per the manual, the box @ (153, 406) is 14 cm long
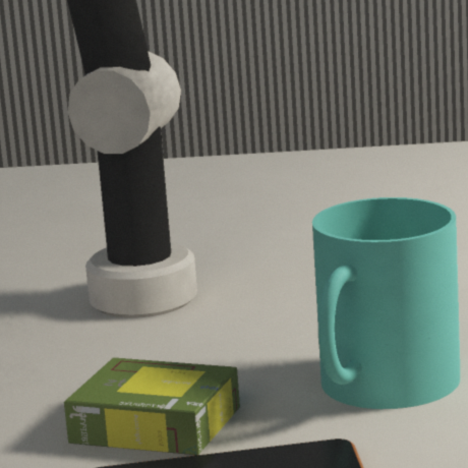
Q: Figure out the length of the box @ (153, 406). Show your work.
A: Physical size = 14.0 cm (as stated)
There's nothing to calculate: the length is 14.0 cm.
